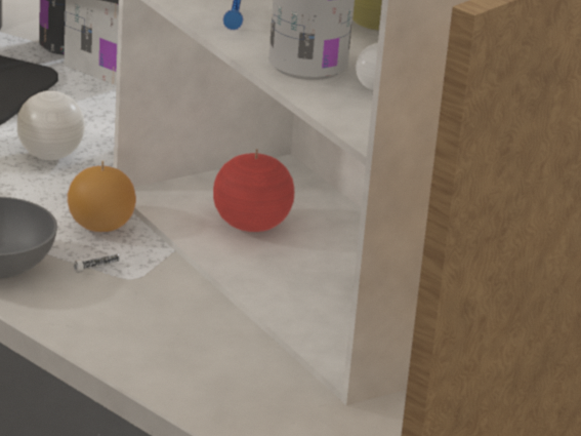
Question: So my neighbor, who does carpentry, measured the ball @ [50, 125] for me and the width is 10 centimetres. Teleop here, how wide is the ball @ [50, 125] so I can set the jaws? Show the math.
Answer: True span = 10.0 cm, as given
There's nothing to calculate: the width is 10.0 cm.
